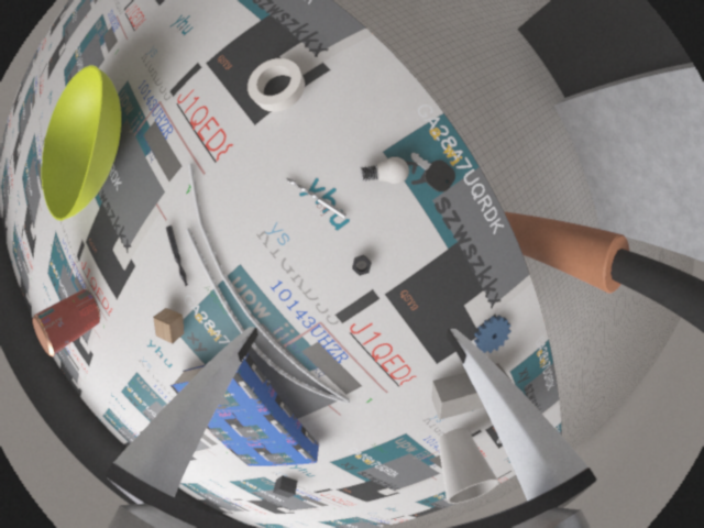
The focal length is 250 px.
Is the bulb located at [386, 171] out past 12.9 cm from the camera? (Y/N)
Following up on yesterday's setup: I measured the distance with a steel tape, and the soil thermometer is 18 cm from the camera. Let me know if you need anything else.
Y

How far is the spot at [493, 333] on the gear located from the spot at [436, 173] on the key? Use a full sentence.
The spot at [493, 333] on the gear and the spot at [436, 173] on the key are 18.6 cm apart.

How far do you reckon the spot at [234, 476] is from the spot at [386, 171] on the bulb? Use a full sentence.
The vector from the spot at [386, 171] on the bulb to the spot at [234, 476] has a length of 63.4 cm.

